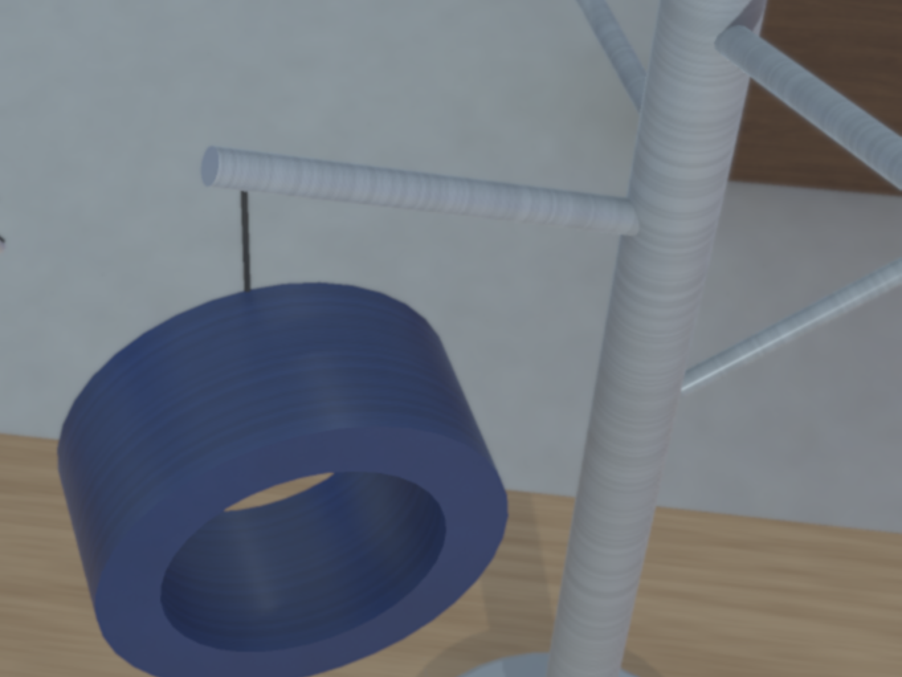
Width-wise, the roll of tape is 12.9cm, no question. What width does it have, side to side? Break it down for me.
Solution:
Physical span = 12.9 cm (your figure)
So the width is 12.9 cm.
